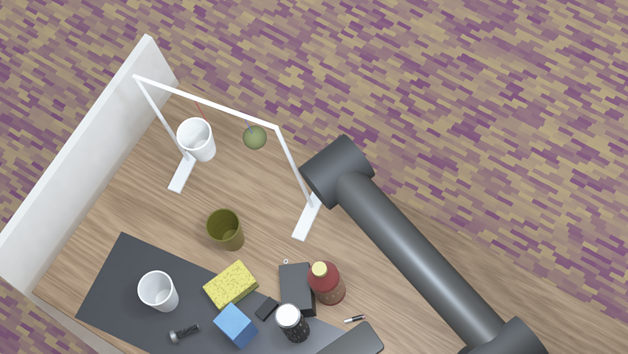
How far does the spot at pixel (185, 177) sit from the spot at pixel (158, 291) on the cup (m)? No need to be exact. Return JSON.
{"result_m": 0.3}
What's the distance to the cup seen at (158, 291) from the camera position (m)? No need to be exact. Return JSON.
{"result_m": 2.9}
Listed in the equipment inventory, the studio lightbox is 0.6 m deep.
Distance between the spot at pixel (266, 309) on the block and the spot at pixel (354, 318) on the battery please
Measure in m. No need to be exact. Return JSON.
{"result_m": 0.2}
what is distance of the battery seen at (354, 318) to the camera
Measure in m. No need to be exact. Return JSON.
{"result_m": 2.8}
